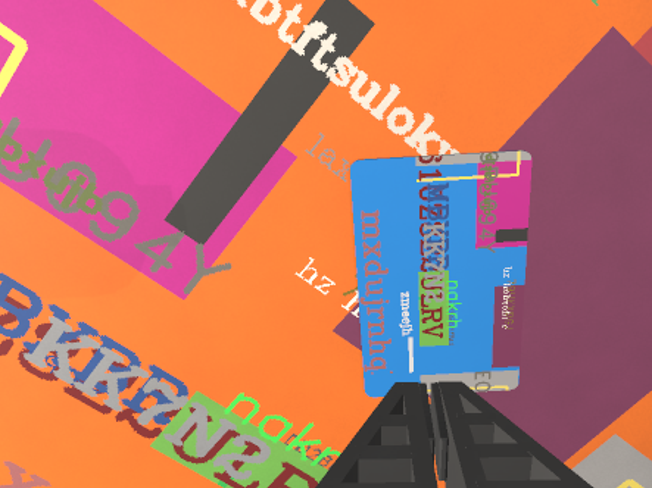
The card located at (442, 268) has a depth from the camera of 20.3 centimeters.
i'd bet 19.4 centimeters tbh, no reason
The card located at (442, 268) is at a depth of 20.3 centimeters.
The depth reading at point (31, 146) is 19.4 centimeters.
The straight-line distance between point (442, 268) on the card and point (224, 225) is 7 centimeters.
